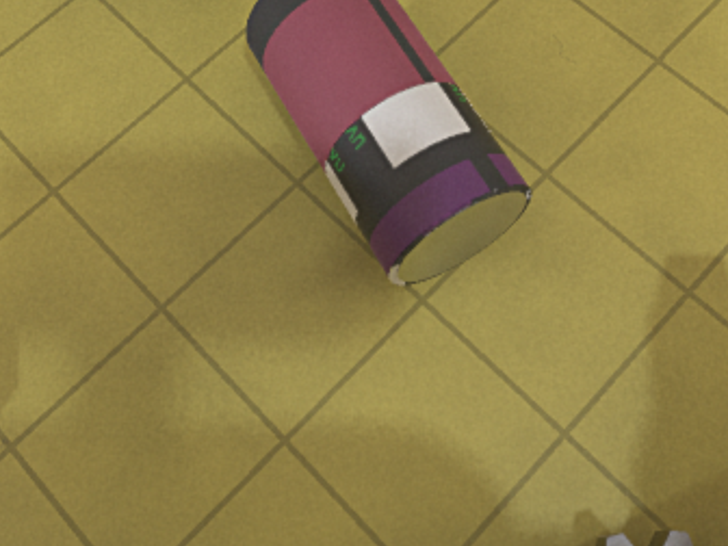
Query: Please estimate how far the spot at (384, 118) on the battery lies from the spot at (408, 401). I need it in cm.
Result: Estimated: 4.6 centimeters.
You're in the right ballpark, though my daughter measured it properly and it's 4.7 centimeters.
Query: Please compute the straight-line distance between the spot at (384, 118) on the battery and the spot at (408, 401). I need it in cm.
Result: It comes to 4.7 centimeters.
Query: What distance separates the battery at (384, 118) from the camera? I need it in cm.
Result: The camera is 12.8 centimeters from the battery at (384, 118).
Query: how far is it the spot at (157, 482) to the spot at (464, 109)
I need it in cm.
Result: I get 7.8 centimeters.
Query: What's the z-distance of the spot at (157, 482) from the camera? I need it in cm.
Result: It's 14.4 centimeters away.
